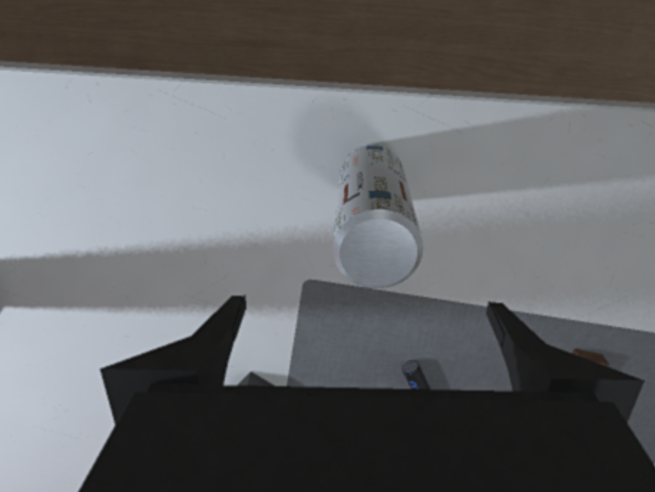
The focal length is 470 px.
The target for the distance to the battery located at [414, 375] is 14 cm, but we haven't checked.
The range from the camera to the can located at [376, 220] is 26 cm.
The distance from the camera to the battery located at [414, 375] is 47 cm.
